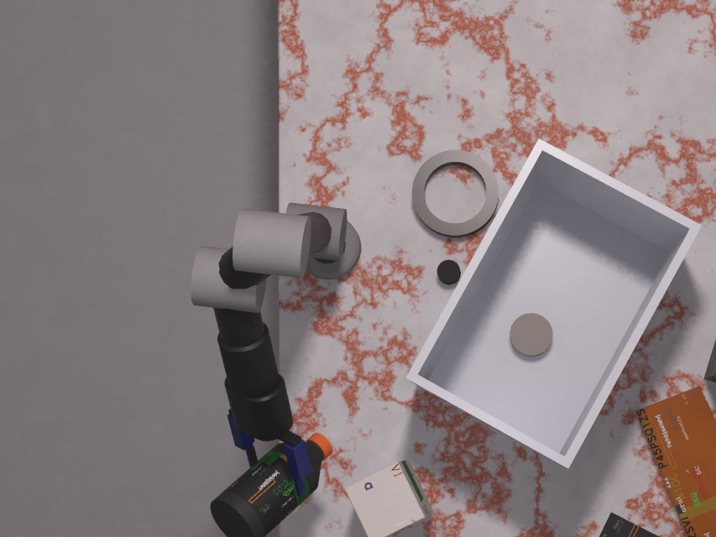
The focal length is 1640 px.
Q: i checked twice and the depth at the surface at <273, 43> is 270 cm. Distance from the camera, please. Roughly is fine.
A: 270 cm
